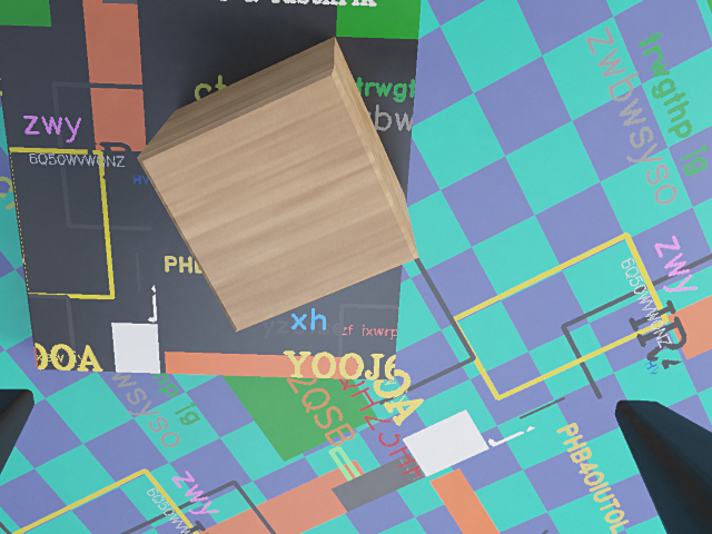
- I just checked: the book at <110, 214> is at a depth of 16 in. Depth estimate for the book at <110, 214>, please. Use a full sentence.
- In camera coordinates, the book at <110, 214> has a depth of 16 in.
